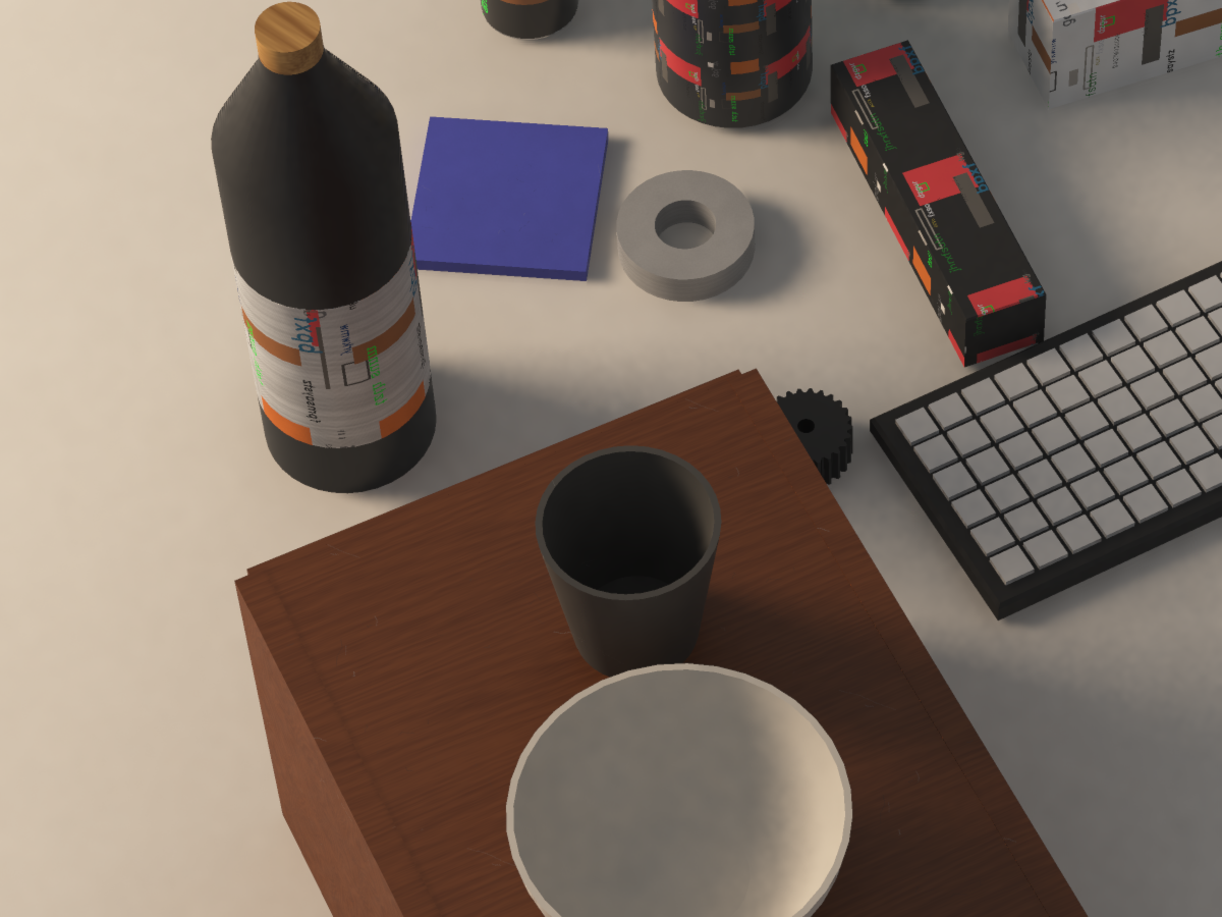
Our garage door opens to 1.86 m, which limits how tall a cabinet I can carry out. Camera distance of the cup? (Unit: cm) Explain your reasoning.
Physical size: about 7.3 cm
Opposite edges: (549, 573), (718, 541)
Size in the image = sqrt((718 - 549)^2 + (573 - 541)^2) = 172 px
Focal length: about 4570 px
Distance = focal length * physical size / size in the image = 4570 * 7.3 / 172 = 194.0 cm
